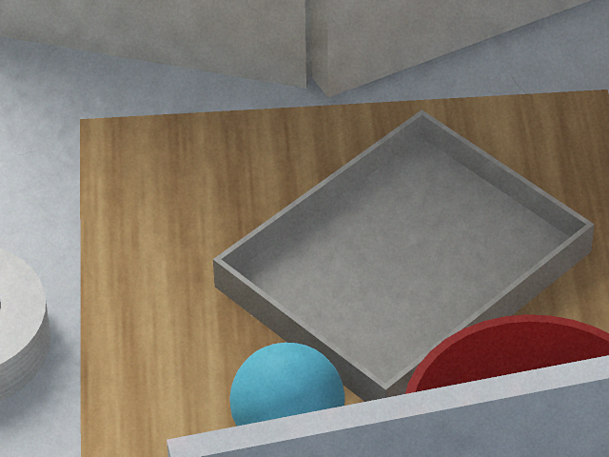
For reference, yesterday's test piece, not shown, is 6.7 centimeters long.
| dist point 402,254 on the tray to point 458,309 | 3 centimeters |
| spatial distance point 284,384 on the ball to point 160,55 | 21 centimeters |
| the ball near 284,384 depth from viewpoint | 77 centimeters |
